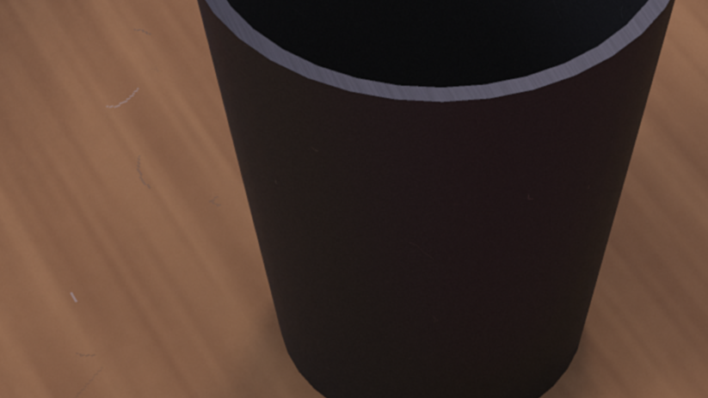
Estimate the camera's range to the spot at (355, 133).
~16 inches.

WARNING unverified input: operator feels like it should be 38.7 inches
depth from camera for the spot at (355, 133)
~16 inches.

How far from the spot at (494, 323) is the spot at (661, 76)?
~4.2 inches.

